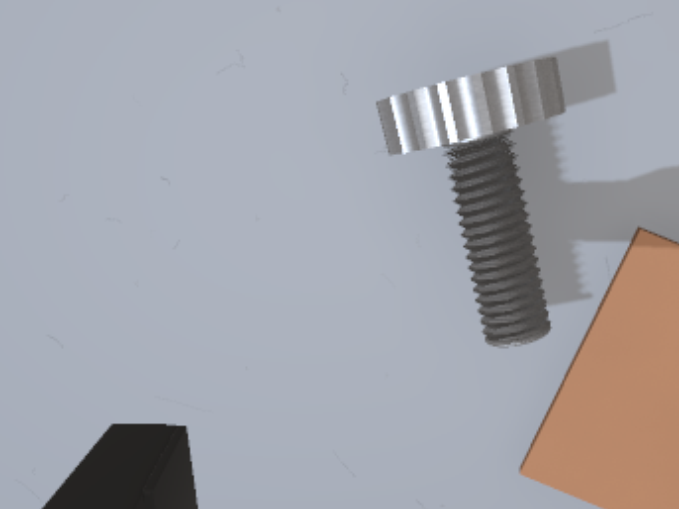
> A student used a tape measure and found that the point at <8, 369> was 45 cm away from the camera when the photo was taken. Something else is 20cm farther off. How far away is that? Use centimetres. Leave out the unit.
65
